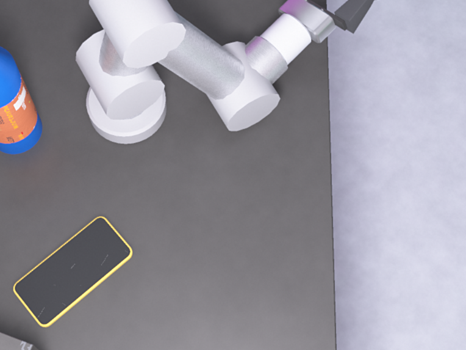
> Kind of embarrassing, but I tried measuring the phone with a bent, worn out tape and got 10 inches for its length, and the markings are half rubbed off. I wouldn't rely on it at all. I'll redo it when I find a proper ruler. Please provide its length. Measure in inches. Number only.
6
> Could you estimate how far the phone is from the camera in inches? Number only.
45.9
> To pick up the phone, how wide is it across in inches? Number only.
2.8
